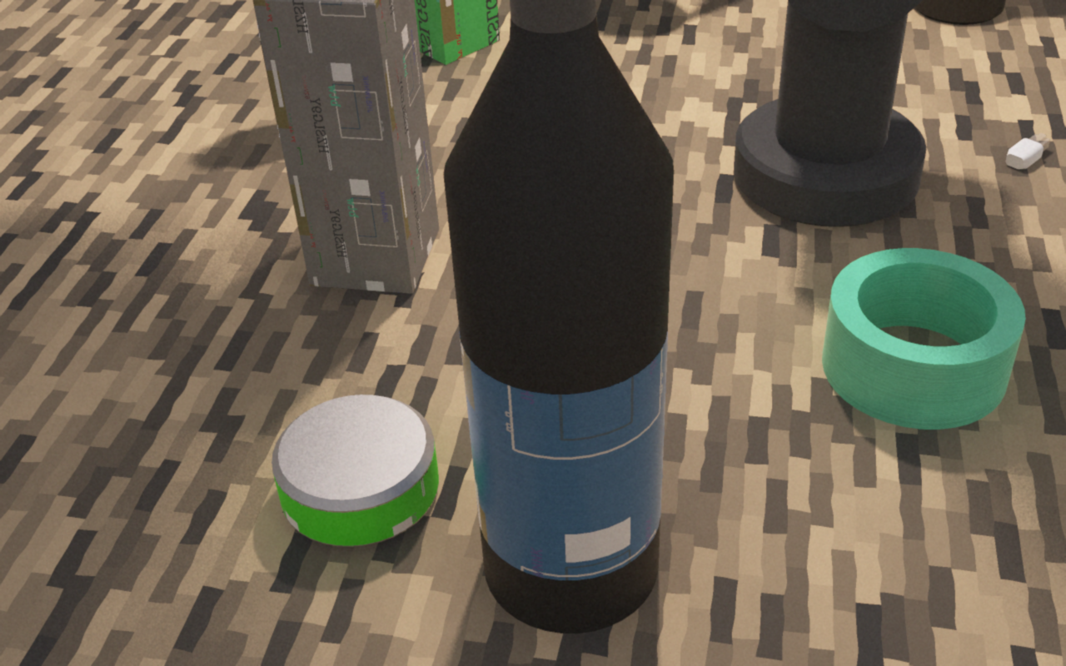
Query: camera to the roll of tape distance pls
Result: 65 cm
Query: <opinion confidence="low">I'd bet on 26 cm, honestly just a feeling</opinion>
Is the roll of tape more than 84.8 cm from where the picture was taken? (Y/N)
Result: N
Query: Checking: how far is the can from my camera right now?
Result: 61.9 cm
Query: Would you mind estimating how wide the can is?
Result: 8.2 cm
